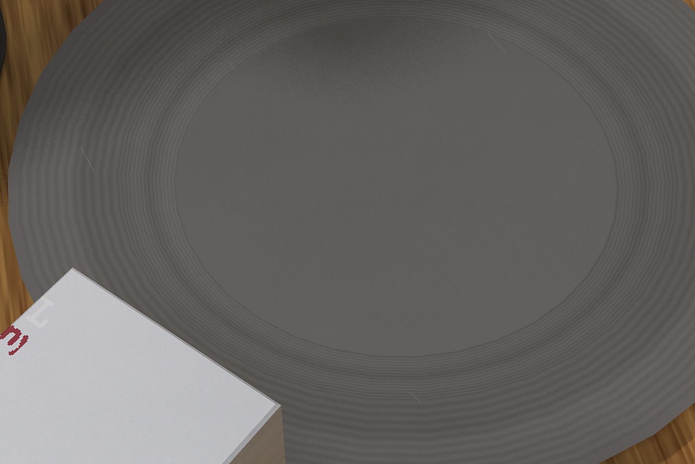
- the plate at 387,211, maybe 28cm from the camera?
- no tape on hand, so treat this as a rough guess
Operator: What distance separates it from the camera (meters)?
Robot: ~0.469 m
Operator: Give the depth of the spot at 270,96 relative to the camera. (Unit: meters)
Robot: ~0.502 m
